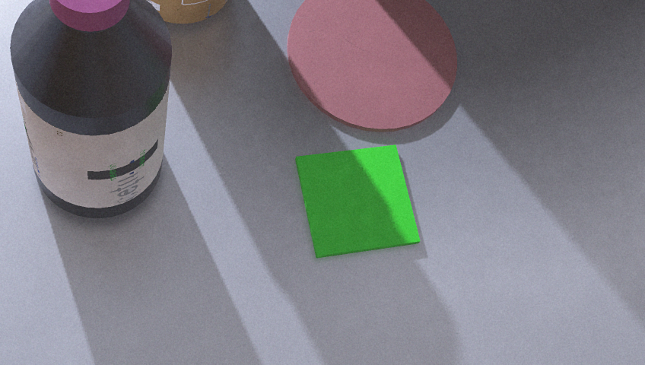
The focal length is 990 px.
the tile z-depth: 52.8 cm
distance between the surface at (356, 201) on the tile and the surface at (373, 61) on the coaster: 8.7 cm
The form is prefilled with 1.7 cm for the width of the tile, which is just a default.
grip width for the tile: 5.7 cm
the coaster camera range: 56.3 cm
